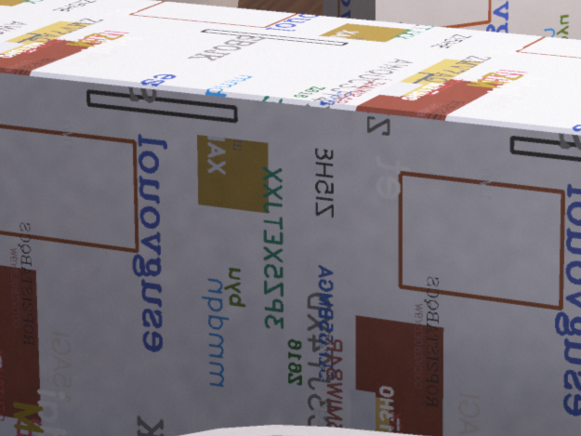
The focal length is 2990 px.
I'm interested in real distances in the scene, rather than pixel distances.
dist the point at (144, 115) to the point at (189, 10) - 66 mm.
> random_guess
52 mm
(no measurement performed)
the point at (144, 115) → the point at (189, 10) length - 66 mm.
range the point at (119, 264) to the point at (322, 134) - 51 mm.
